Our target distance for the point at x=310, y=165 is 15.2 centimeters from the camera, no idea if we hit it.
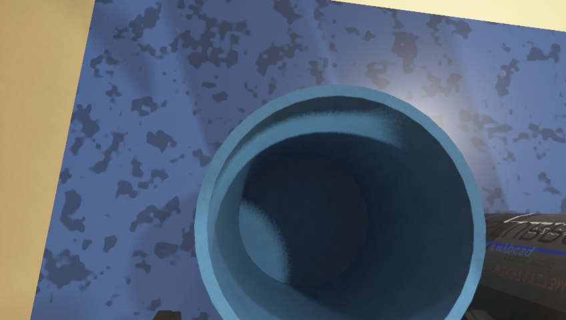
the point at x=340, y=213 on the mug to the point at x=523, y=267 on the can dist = 9.4 centimeters.
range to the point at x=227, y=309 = 9.1 centimeters.
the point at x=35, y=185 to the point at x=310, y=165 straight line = 14.1 centimeters.
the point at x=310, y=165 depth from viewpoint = 19.9 centimeters.
